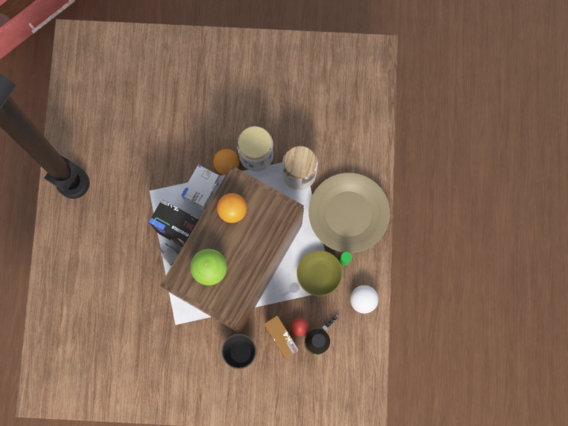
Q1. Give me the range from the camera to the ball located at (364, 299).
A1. The camera is 205 centimeters from the ball located at (364, 299).

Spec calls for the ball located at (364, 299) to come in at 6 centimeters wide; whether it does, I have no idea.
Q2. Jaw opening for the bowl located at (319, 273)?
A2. My estimate is 11 centimeters.

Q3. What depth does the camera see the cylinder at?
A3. About 207 centimeters from the camera.

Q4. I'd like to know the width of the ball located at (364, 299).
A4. Somewhere near 7 centimeters.

